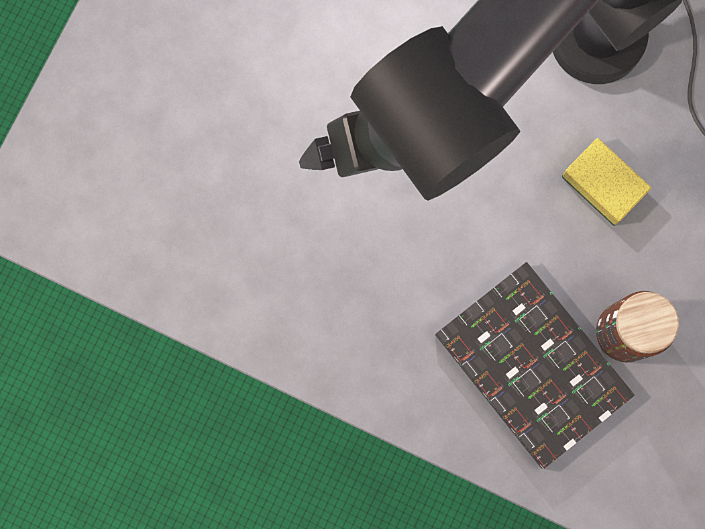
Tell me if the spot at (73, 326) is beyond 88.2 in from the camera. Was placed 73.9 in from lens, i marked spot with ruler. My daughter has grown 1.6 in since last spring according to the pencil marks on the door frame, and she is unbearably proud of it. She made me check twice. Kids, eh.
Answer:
no
